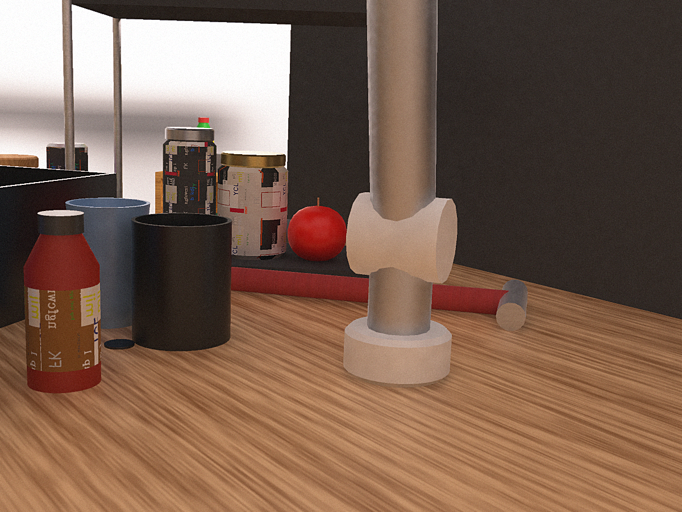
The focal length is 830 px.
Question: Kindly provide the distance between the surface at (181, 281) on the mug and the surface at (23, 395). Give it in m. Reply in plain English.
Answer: About 0.15 meters, straight-line.

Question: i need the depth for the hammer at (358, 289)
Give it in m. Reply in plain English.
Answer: 0.838 meters from the camera.

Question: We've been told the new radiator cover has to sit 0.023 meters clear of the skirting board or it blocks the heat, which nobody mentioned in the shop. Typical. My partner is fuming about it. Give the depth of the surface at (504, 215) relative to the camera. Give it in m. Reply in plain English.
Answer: About 1.01 meters.

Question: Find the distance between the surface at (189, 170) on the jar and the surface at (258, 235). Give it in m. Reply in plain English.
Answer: My estimate is 0.11 meters.

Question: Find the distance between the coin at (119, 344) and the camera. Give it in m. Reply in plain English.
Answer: Roughly 0.671 meters.

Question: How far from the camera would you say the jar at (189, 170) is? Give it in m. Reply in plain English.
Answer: That's 0.964 meters.

